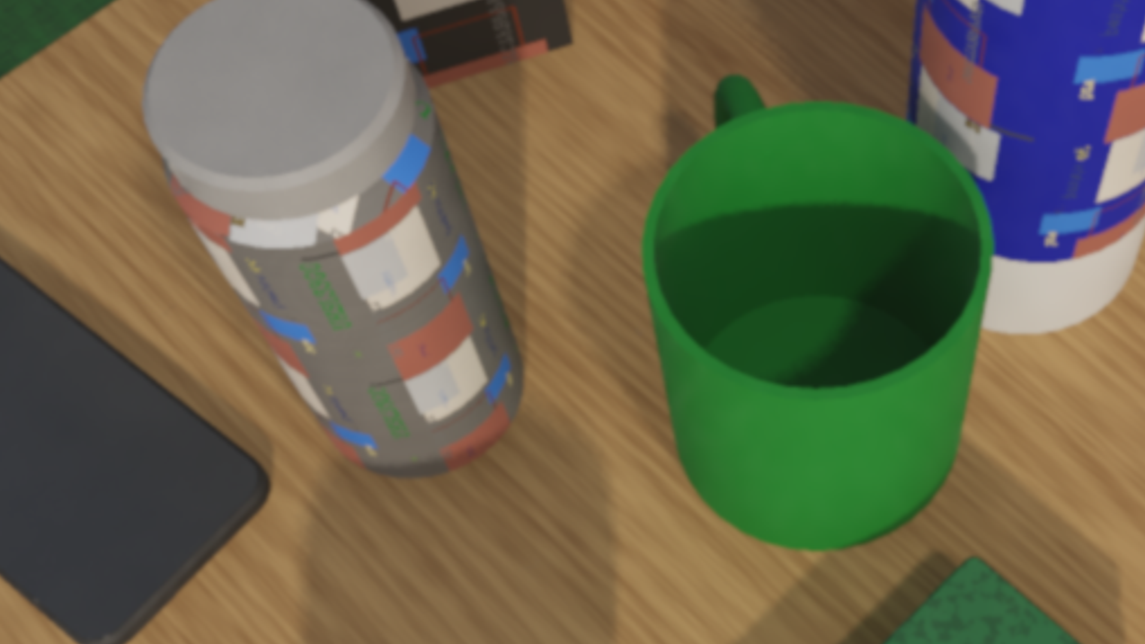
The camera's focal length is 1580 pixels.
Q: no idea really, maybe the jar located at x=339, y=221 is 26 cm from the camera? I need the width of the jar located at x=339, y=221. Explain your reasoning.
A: Distance ~ 37.3 cm
Endpoints: (237, 293), (454, 164)
Size in the image = sqrt((454 - 237)**2 + (293 - 164)**2) = 252 px
Real size = distance * size in the image / focal length = 37.3 * 252 / 1580 = 5.9 cm
